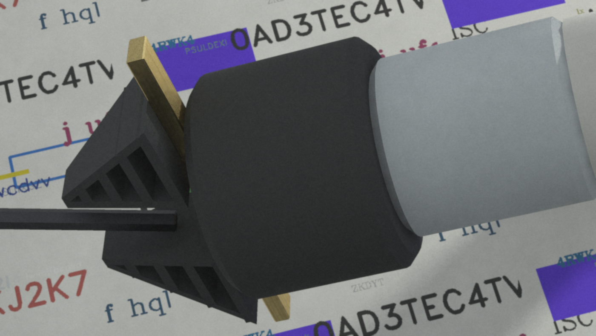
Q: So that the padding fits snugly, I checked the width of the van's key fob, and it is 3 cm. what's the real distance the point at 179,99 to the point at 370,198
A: 7 cm
